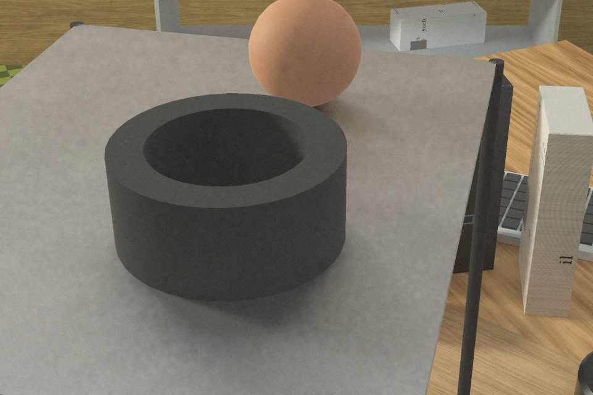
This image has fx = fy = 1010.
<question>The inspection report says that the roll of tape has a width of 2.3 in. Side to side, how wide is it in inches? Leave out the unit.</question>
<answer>2.3</answer>
